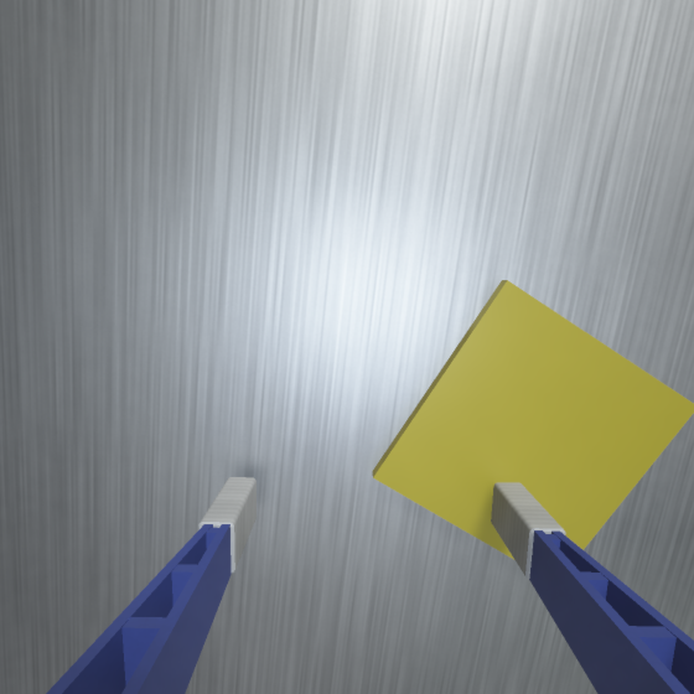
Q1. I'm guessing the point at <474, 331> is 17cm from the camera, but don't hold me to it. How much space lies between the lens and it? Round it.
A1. approximately 11cm

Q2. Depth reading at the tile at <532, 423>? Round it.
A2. approximately 11cm

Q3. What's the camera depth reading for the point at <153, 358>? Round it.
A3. approximately 11cm

